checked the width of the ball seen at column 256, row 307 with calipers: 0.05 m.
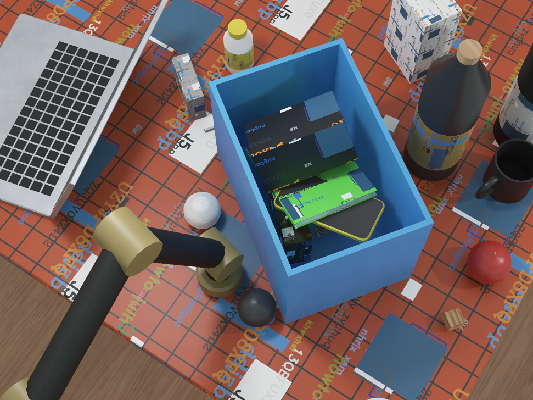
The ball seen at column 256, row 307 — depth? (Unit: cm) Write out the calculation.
Actual size = 5.0 cm (given)
Opposite edges: (237, 307), (275, 307)
Size in pixels = 275 - 237 = 38 px
Focal length ≈ 890 px
Distance from the camera = focal length · actual size / size in pixels = 890 · 5.0 / 38 = 117.1 cm
